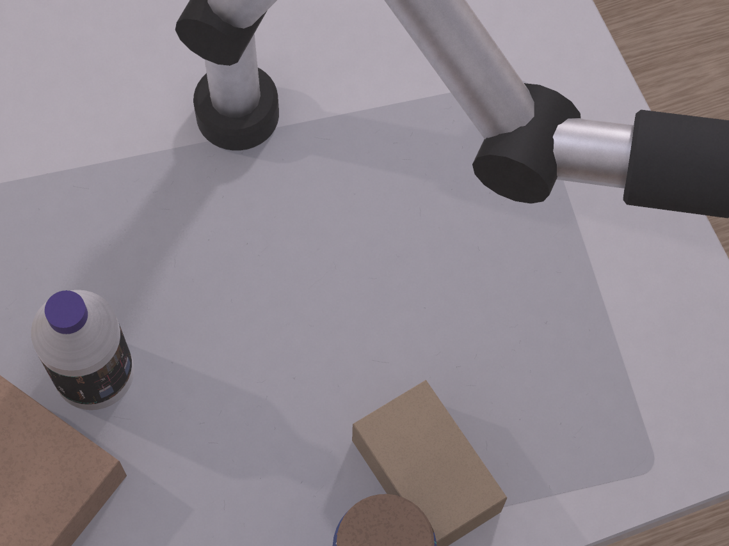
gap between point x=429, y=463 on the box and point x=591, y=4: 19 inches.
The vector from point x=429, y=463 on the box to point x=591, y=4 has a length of 19 inches.
